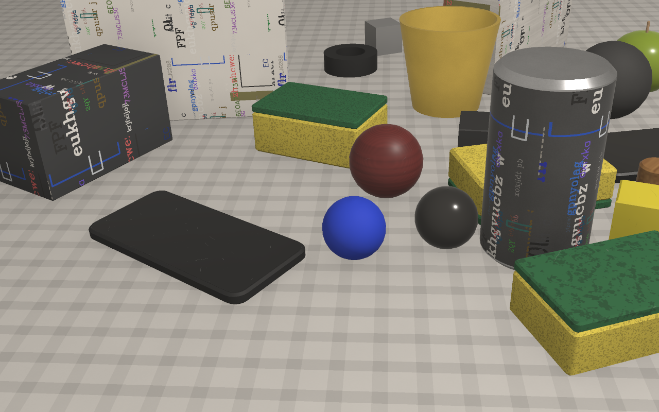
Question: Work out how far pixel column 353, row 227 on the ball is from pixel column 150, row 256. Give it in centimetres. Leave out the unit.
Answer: 13

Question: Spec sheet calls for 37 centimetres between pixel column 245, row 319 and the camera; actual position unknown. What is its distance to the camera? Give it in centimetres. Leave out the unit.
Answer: 40.5

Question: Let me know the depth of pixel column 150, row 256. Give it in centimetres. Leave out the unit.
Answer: 45

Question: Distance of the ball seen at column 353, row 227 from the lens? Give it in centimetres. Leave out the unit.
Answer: 42.9

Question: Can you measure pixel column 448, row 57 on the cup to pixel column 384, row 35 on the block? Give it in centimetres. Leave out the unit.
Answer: 20.7

